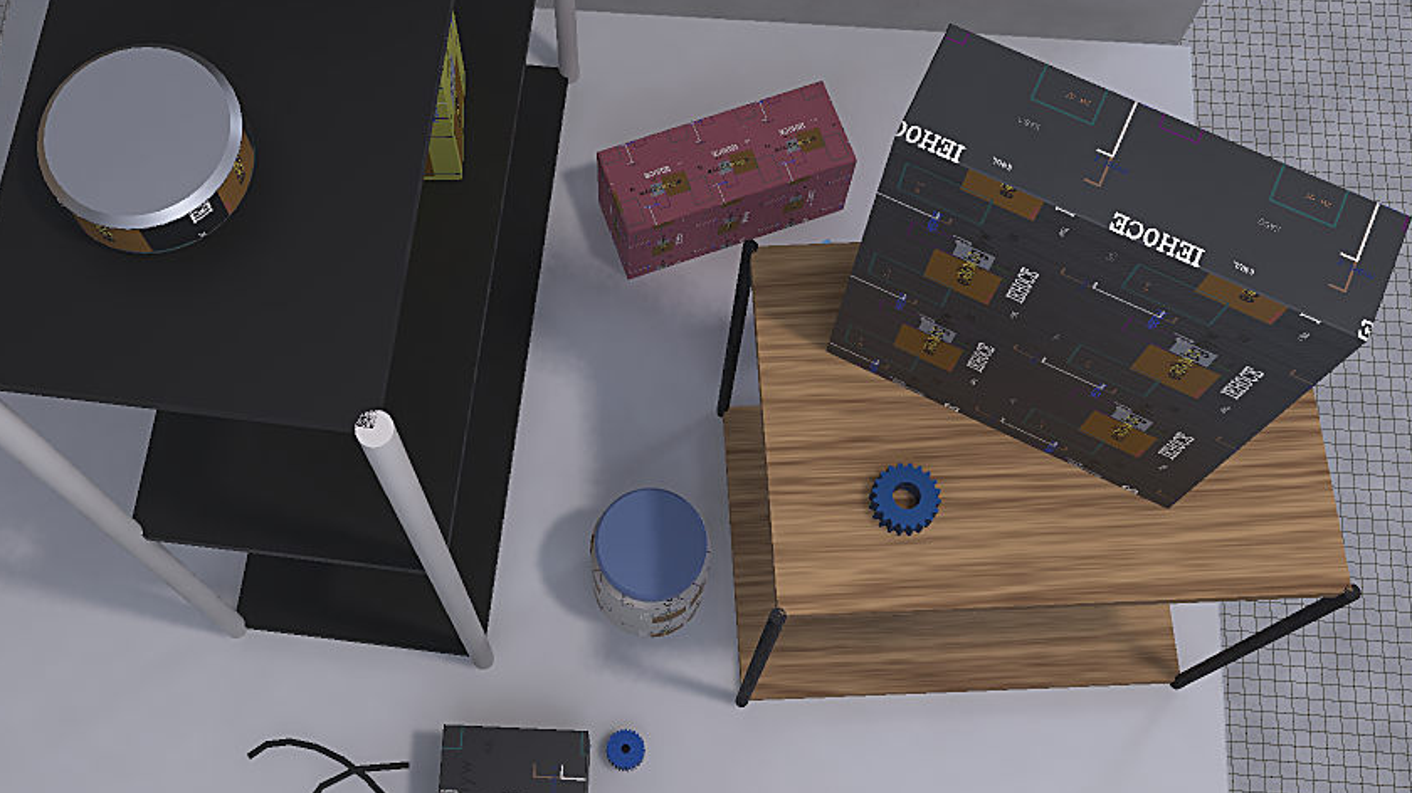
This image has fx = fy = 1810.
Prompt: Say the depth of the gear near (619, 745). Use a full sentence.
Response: The depth of the gear near (619, 745) is 123.5cm.

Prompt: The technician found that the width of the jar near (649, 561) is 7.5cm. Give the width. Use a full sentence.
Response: For the jar near (649, 561), the width is 7.5cm.

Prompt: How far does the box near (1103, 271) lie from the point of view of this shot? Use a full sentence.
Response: The box near (1103, 271) sits 76.6cm from the camera.

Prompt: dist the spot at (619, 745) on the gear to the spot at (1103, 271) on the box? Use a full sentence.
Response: As the crow flies, the spot at (619, 745) on the gear to the spot at (1103, 271) on the box is 60.8cm.

